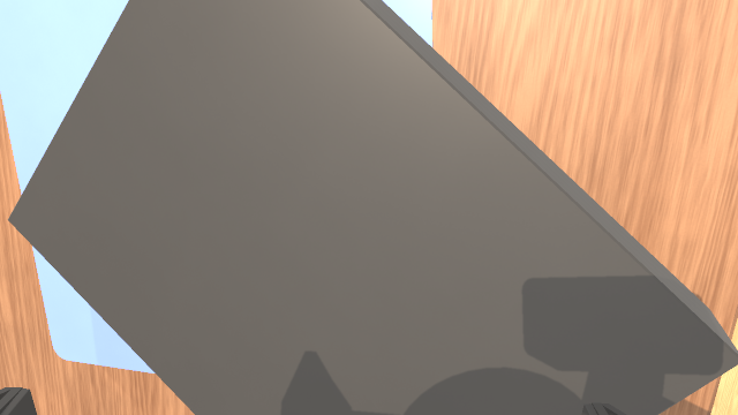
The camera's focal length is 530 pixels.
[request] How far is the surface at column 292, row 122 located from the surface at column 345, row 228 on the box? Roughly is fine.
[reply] 5 cm
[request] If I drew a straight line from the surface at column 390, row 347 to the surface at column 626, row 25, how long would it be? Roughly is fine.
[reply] 15 cm
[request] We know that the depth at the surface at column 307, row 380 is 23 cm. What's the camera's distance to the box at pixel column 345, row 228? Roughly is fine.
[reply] 21 cm
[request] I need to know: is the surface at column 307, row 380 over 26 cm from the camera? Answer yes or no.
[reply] no
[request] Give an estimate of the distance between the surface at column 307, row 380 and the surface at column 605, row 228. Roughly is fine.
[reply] 14 cm
